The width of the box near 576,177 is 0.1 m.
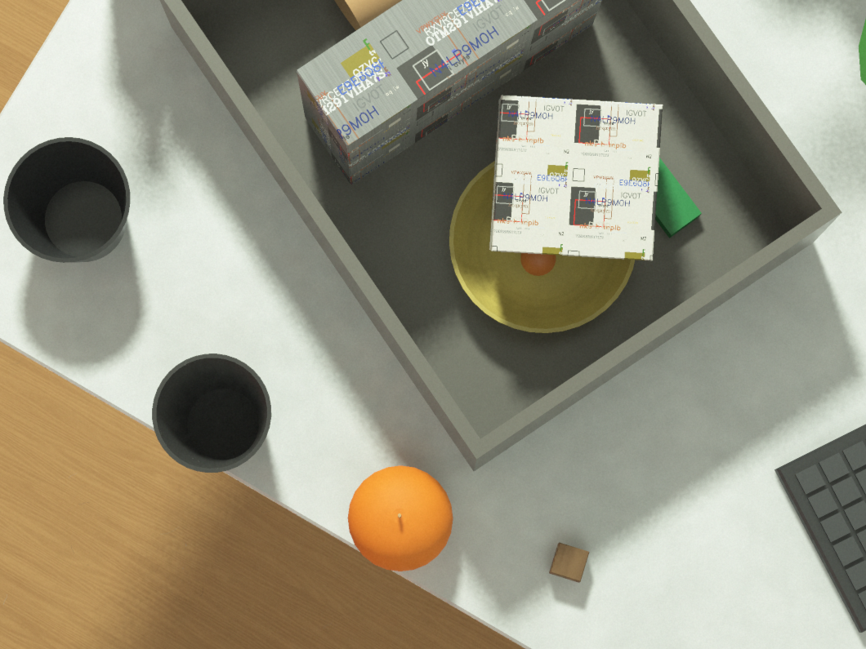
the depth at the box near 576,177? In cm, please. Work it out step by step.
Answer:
Real size ~ 10.0 cm (given)
Edge pixels: (494, 172), (657, 182)
Size in pixels = sqrt((657 - 494)**2 + (182 - 172)**2) = 163 px
Focal length ~ 2330 px
Distance from the camera = focal length * real size / size in pixels = 2330 * 10.0 / 163 = 142.9 cm
